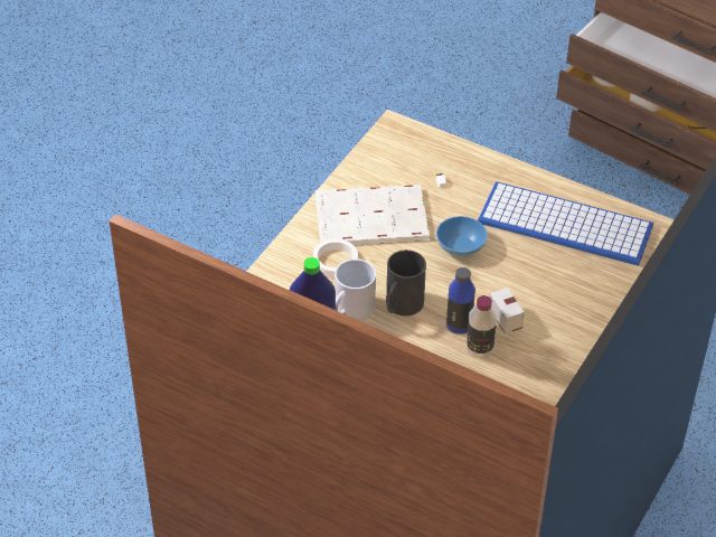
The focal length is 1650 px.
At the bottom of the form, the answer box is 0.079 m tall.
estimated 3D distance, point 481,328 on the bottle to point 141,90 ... 2.1 m.
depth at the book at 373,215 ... 3.6 m.
